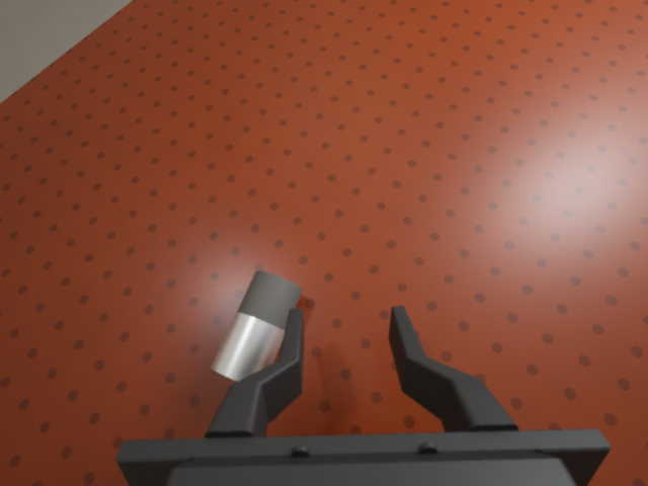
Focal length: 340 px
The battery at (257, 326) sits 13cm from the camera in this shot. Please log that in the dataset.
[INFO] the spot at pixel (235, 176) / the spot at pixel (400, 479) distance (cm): 15.4
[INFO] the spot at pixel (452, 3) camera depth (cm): 22.3
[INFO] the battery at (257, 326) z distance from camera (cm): 13
